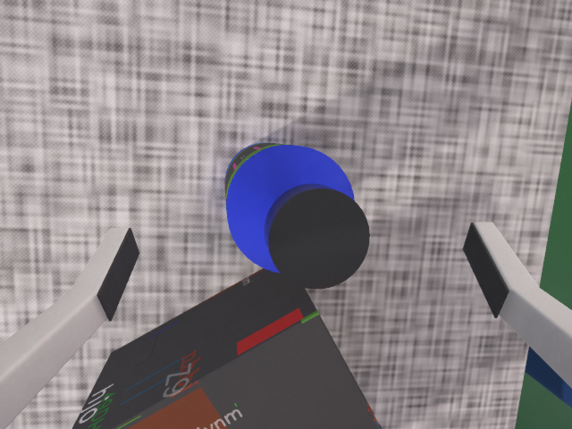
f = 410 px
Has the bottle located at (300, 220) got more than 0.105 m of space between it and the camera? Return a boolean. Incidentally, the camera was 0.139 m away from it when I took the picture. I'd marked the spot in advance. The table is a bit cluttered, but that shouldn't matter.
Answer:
true
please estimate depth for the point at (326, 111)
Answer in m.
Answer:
0.319
